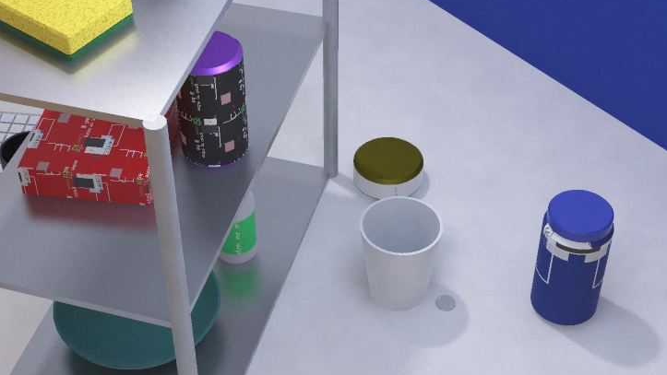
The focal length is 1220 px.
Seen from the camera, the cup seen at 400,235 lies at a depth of 1.372 metres.
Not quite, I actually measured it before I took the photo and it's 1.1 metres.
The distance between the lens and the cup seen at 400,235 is 1.1 metres.
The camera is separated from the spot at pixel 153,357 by 1.038 metres.
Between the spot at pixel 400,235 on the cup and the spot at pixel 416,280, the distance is 0.056 metres.
